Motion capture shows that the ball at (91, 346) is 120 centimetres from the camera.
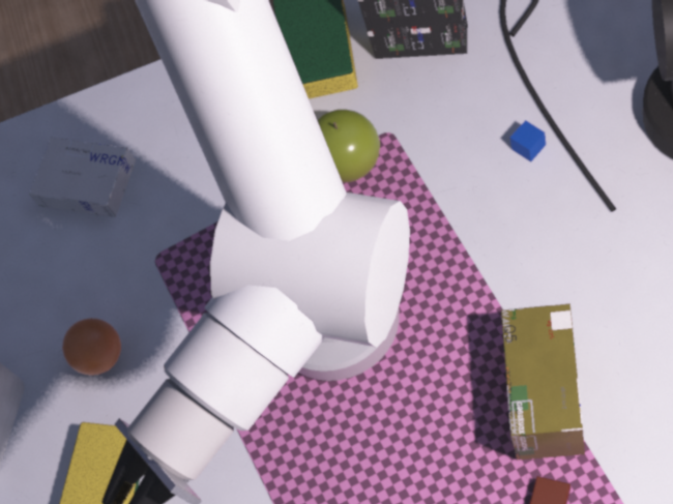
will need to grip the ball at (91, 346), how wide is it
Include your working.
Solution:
Depth ≈ 120.0 cm (from the question)
Opposite edges: (65, 333), (117, 359)
Size in the image = √((117 − 65)² + (359 − 333)²) = 58 px
Focal length ≈ 1290 px
Physical size = depth × size in the image ÷ focal length = 120.0 × 58 ÷ 1290 = 5.4 cm
